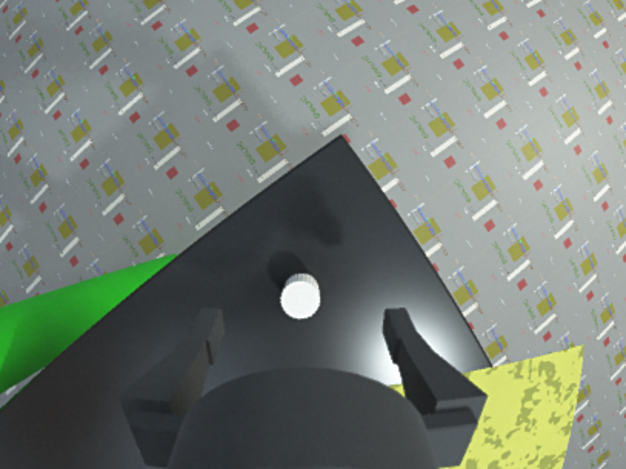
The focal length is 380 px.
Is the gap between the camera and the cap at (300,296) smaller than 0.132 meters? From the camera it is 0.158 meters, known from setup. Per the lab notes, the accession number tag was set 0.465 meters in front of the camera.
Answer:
Nope.
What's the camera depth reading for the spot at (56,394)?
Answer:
0.182 meters.
